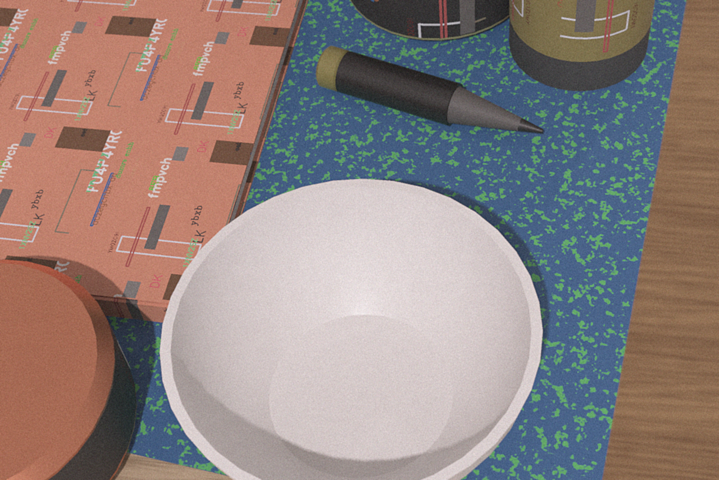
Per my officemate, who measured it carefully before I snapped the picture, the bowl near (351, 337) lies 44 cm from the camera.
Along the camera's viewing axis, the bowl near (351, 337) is 44 cm out.
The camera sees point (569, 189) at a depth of 47.8 cm.
